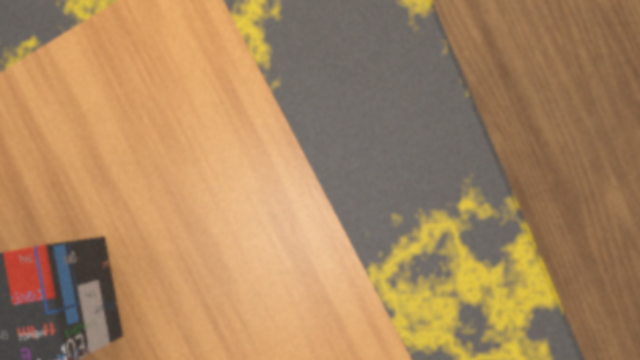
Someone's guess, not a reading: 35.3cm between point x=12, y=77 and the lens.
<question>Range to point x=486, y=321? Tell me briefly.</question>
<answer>Close to 25.8cm.</answer>
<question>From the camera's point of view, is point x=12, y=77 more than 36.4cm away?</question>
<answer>no</answer>
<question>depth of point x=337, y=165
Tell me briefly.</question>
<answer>26.5cm or so.</answer>
